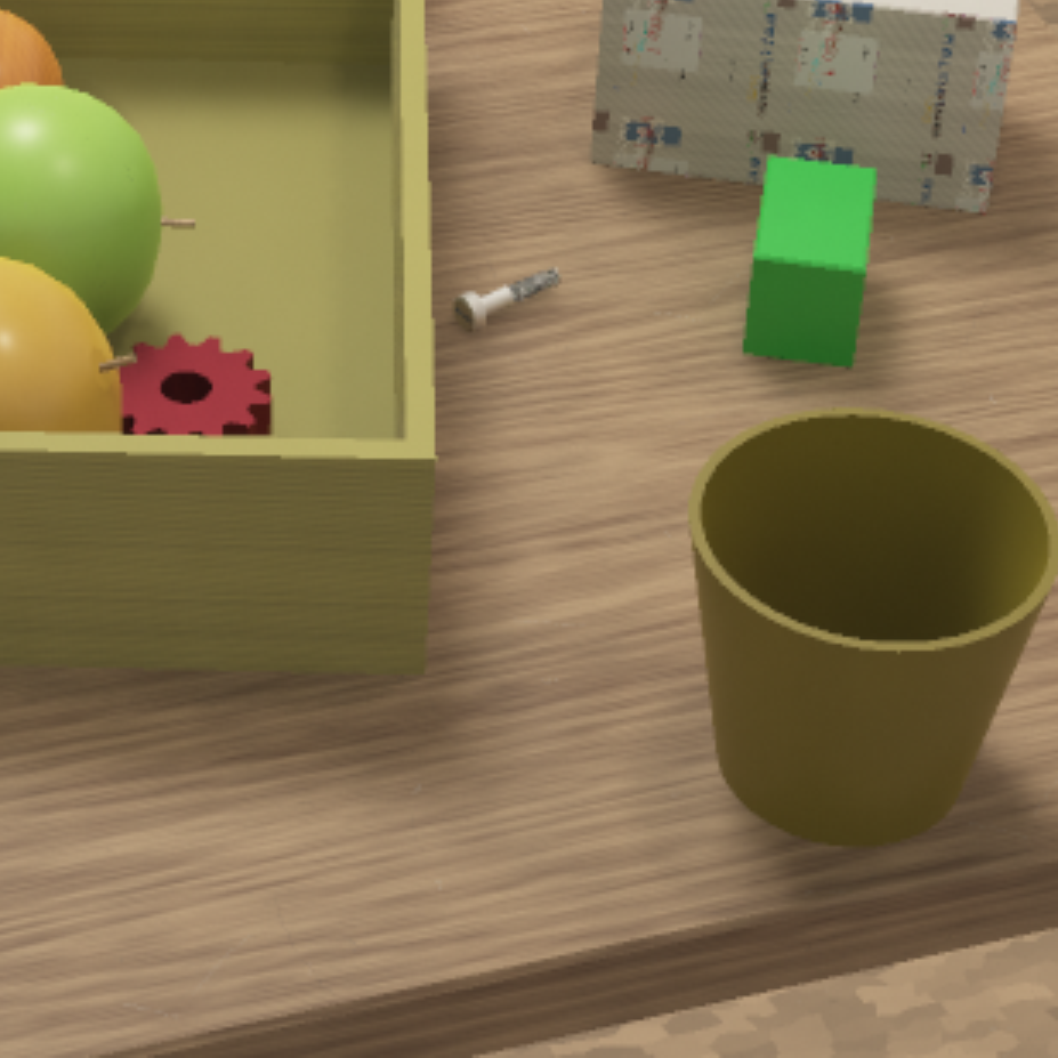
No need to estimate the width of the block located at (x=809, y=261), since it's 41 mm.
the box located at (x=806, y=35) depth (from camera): 1352 mm.
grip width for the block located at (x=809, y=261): 41 mm.
